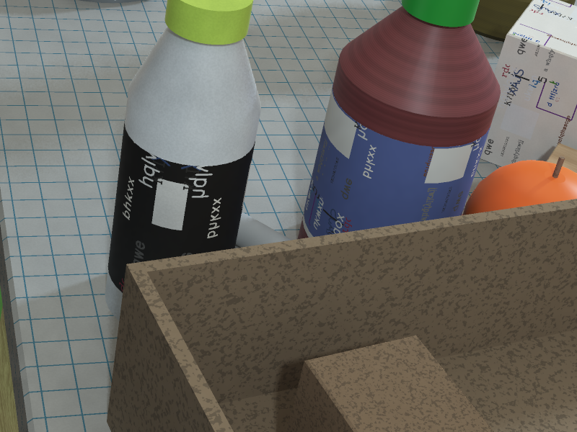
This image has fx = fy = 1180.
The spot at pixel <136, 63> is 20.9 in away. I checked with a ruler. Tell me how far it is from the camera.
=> 20.9 in
